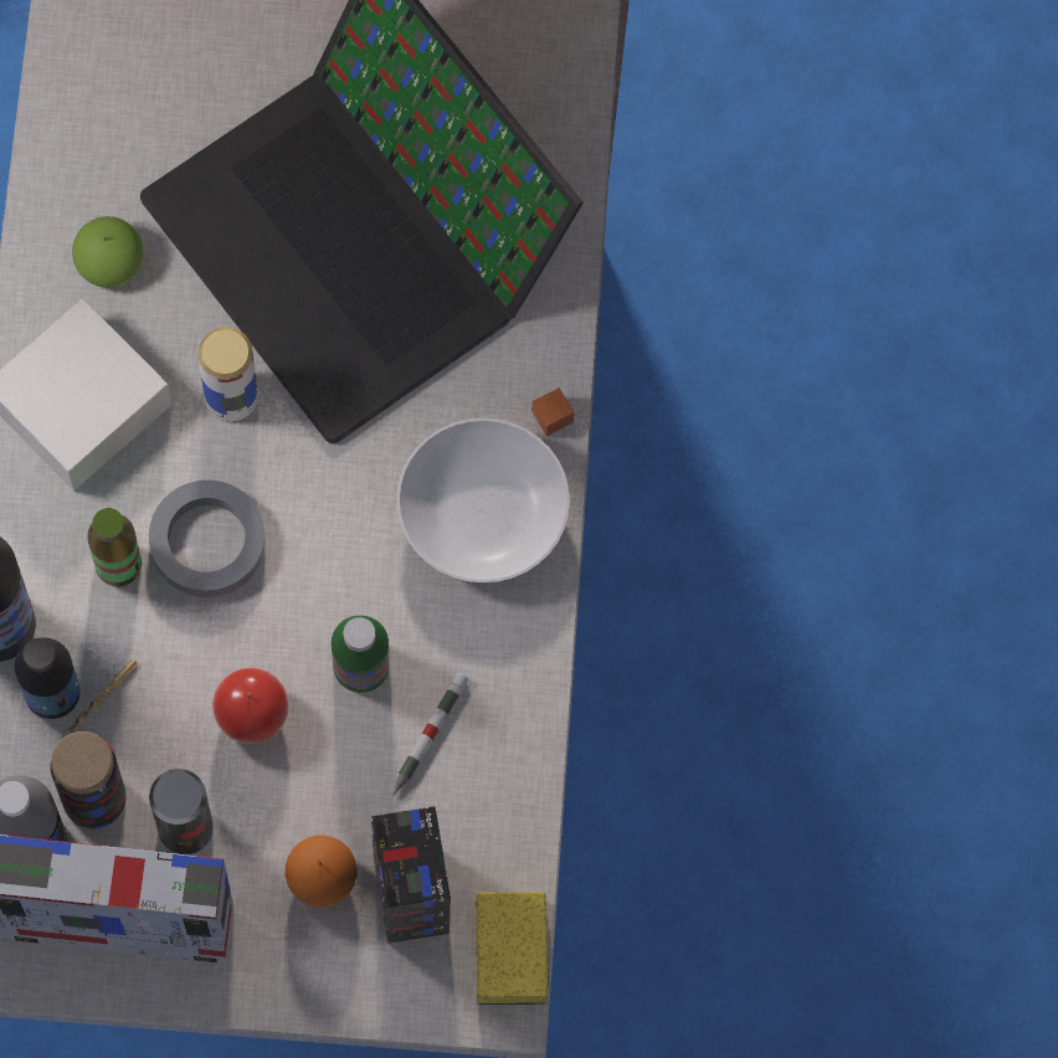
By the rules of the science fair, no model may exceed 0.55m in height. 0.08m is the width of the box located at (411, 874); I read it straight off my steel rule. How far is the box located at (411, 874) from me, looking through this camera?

4.69m

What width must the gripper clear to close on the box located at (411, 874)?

0.08m

